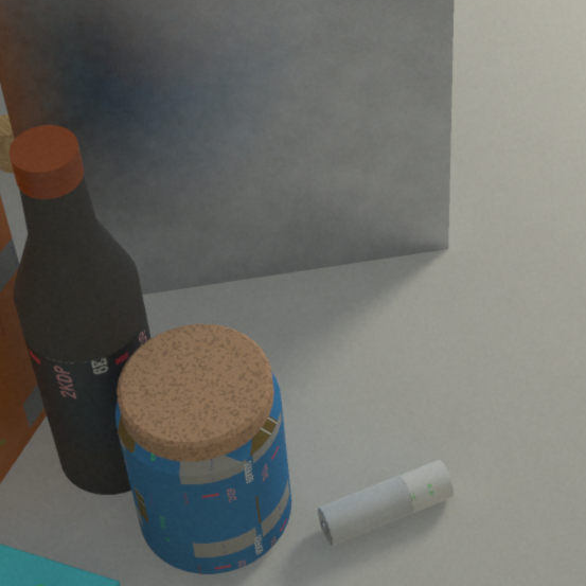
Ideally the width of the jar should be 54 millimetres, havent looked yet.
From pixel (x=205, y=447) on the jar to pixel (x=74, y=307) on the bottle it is 90 millimetres.
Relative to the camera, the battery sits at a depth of 806 millimetres.
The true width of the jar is 76 millimetres.
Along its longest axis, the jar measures 131 millimetres.
